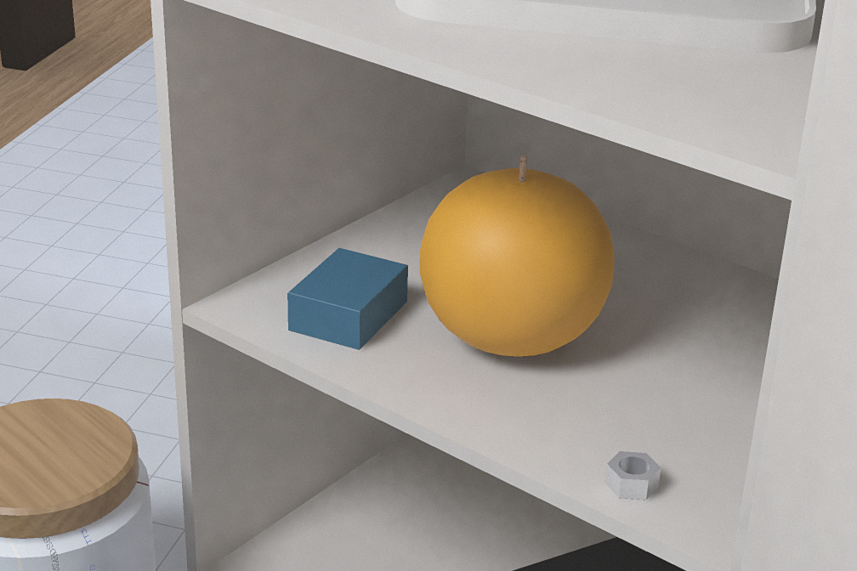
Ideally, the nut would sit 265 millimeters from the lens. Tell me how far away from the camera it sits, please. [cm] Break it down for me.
Physical size ≈ 1.8 cm
Opposite edges: (606, 473), (659, 477)
Apparent size = √((659 − 606)² + (477 − 473)²) = 53 px
Focal length ≈ 1520 px
Distance = focal length × physical size / apparent size = 1520 × 1.8 / 53 = 51.6 cm
